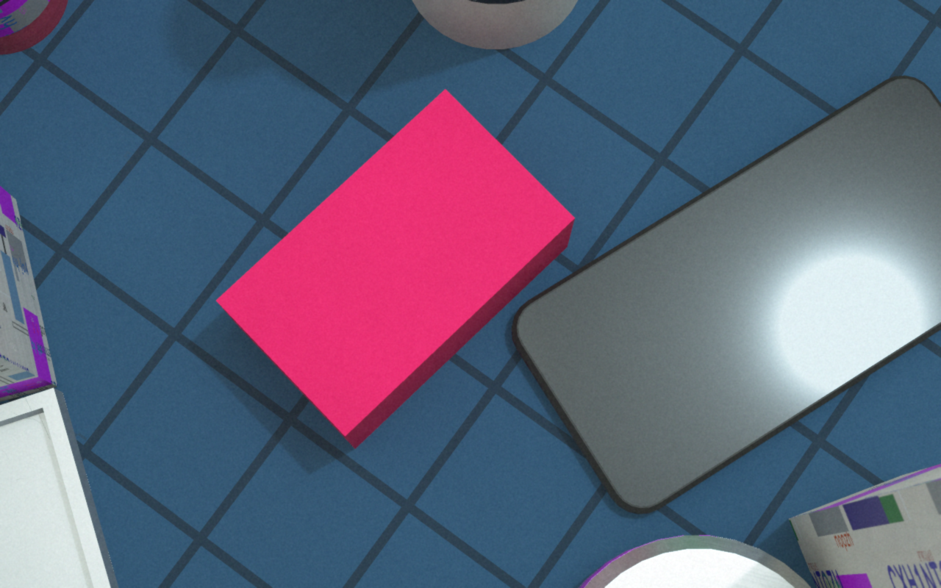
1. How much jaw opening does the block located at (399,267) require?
Around 61 millimetres across.
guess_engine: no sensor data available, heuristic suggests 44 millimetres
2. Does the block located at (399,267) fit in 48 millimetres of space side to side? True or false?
False.
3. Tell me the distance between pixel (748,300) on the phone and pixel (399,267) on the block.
Around 110 millimetres.
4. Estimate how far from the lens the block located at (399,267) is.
Around 461 millimetres.
